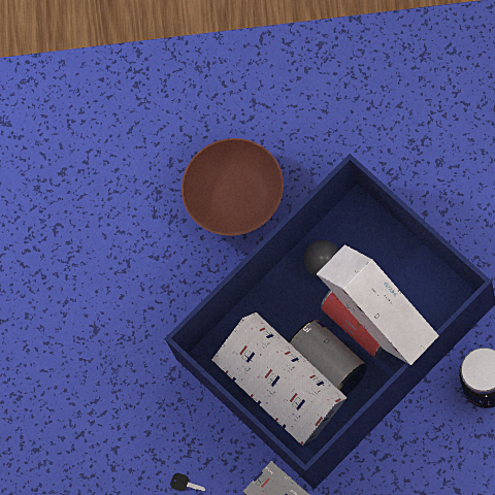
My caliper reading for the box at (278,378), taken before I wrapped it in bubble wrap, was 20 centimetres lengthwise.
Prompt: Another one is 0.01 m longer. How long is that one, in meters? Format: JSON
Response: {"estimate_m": 0.21}

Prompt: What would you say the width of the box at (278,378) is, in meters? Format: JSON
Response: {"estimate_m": 0.1}

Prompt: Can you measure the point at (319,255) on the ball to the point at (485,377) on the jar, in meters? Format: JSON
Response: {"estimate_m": 0.33}

